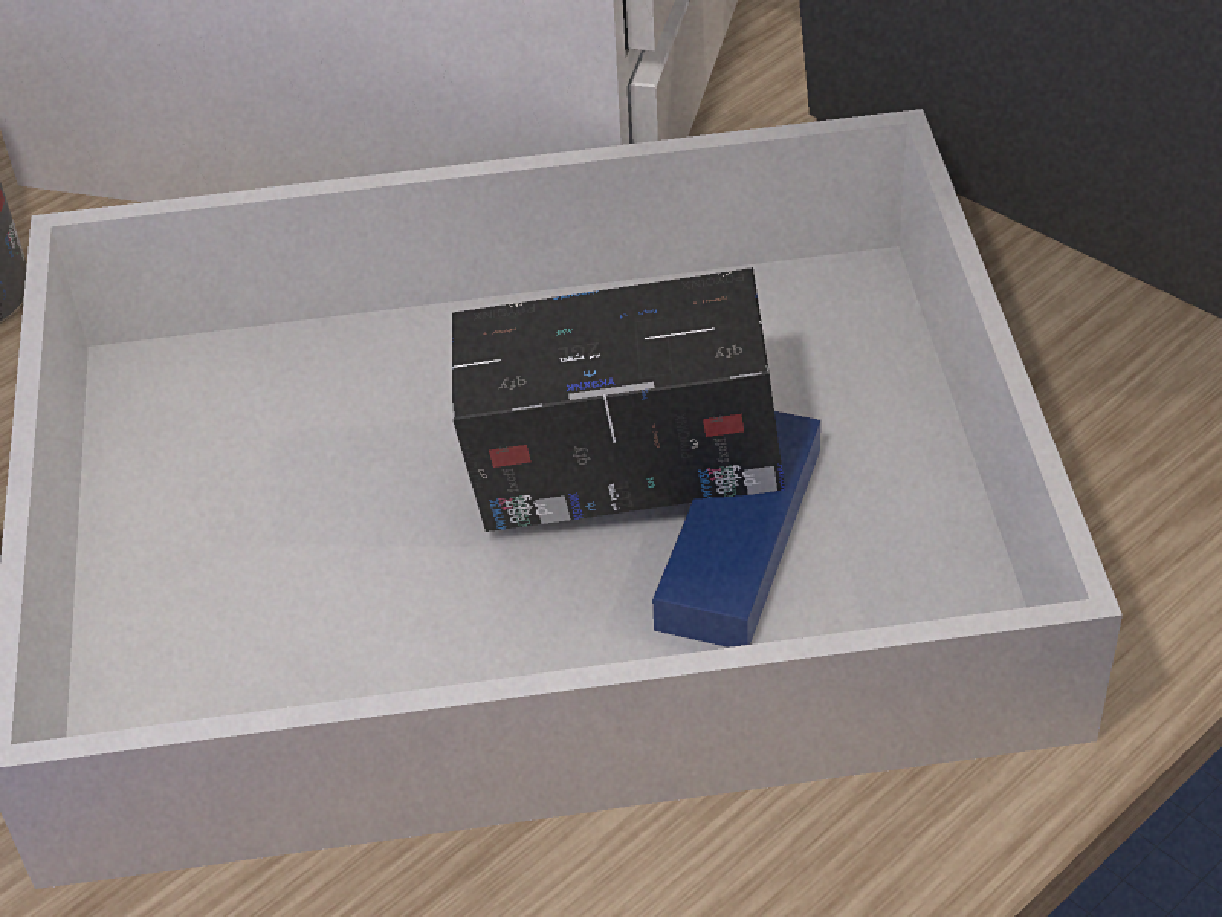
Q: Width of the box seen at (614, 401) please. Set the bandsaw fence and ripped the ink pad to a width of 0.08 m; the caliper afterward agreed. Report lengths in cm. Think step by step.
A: Depth ≈ 81.9 cm
Edges: (454, 423), (769, 378)
Span in the image = √((769 - 454)² + (423 - 378)²) = 318 px
Focal length ≈ 2110 px
Real span = depth · span in the image / focal length = 81.9 · 318 / 2110 = 12.3 cm
